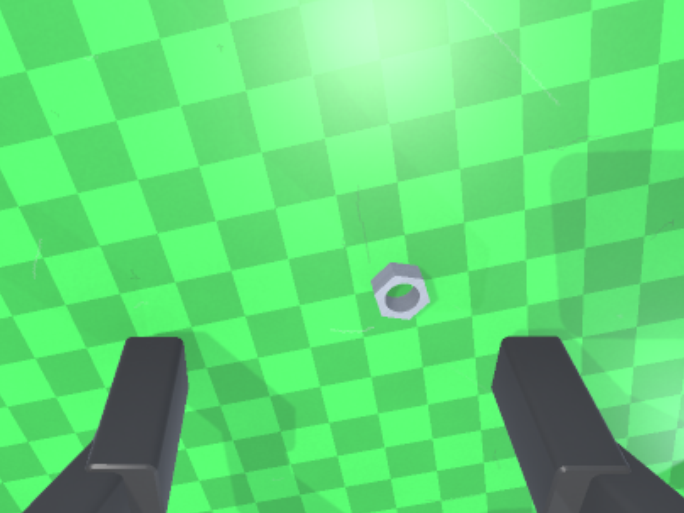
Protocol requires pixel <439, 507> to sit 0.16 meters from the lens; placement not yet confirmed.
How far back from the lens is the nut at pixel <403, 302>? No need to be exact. About 0.13 meters
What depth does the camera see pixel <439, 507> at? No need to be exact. About 0.17 meters
